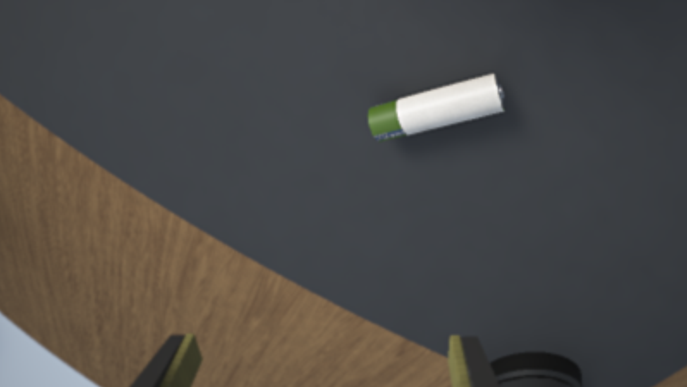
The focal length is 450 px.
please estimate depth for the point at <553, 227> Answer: roughly 24.5 centimeters
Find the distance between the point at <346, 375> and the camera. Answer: roughly 204.6 centimeters
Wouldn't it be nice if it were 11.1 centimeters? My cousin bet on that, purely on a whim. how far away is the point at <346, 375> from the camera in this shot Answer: roughly 204.6 centimeters
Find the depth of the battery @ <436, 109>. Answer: roughly 20.5 centimeters
